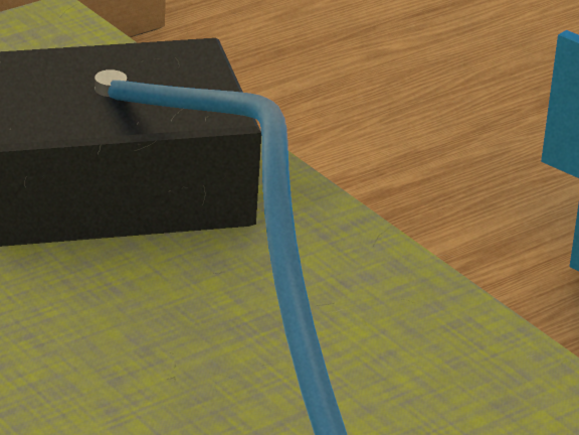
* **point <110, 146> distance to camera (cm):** 90
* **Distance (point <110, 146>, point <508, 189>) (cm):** 150
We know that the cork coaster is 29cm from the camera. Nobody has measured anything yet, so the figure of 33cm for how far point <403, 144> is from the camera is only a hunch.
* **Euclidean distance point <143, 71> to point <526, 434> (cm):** 22
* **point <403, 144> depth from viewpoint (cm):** 244
